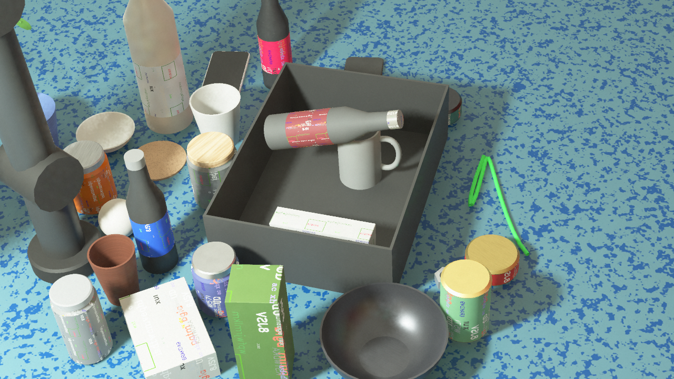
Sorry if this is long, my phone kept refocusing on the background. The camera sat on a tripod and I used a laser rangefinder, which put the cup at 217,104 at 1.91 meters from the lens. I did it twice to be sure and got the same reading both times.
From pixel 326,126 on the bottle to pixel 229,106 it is 0.29 meters.
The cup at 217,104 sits 1.91 meters from the camera.
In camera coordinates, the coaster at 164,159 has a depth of 1.88 meters.
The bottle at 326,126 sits 1.69 meters from the camera.
